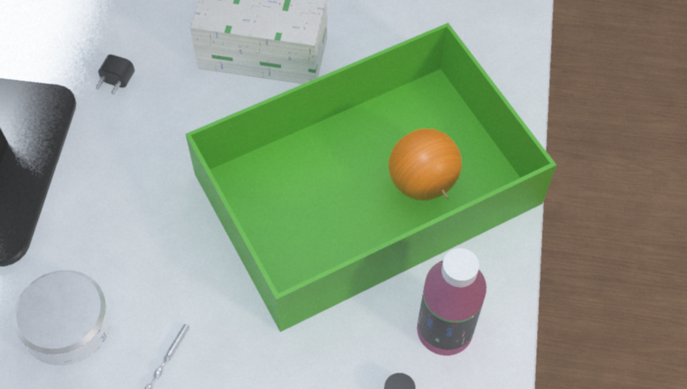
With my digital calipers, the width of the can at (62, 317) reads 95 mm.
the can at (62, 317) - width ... 95 mm
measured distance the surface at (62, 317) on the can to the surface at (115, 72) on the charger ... 330 mm
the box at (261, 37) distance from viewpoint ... 1180 mm
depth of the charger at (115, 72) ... 1217 mm
